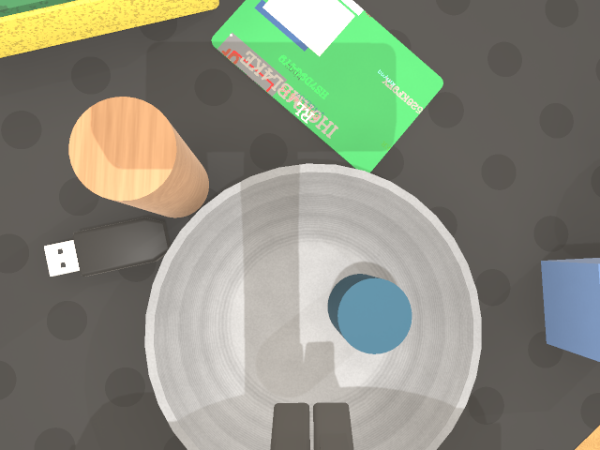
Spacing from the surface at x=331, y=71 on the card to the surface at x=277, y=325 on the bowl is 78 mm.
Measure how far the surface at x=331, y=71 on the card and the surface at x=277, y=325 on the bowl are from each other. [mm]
78 mm
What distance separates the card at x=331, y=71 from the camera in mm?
about 146 mm
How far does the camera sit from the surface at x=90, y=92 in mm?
about 140 mm
